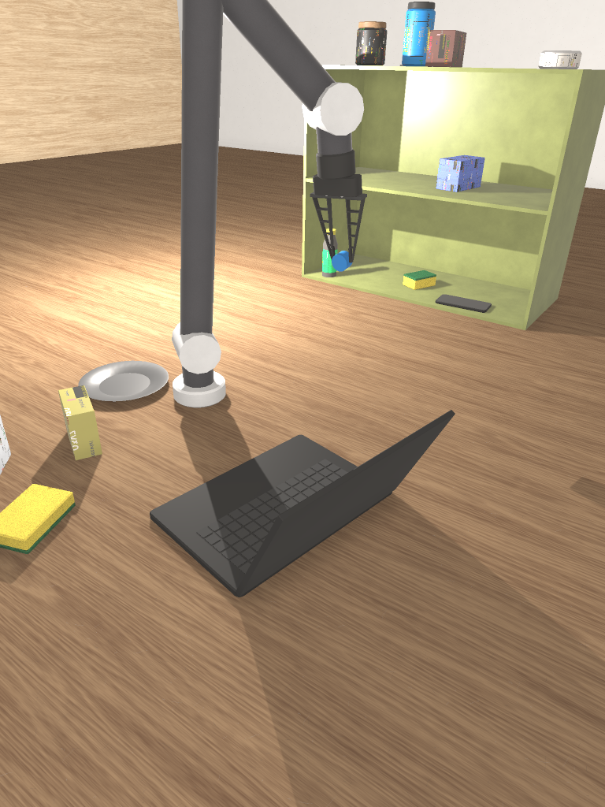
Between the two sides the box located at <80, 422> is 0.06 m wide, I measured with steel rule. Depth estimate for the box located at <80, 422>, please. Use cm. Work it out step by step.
Real size = 6.0 cm (your figure)
Endpoints: (66, 425), (95, 418)
Apparent size = √((95 − 66)² + (425 − 418)²) = 30 px
Focal length ≈ 590 px
Distance = focal length × real size / apparent size = 590 × 6.0 / 30 = 118.0 cm
